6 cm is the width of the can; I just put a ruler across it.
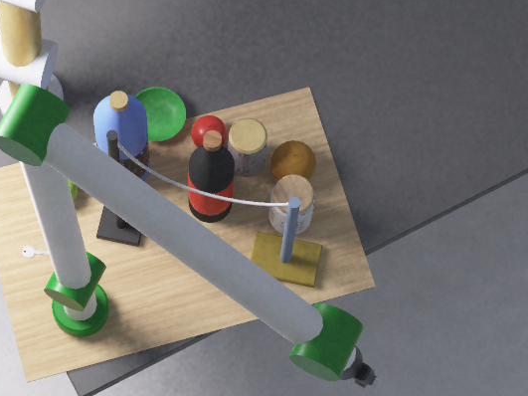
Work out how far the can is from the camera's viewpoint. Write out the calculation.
Actual span = 6.0 cm (from the question)
Edges: (228, 145), (265, 148)
Apparent span = sqrt((265 - 228)**2 + (148 - 145)**2) = 37 px
Focal length ~ 1830 px
Depth = focal length * actual span / apparent span = 1830 * 6.0 / 37 = 296.8 cm
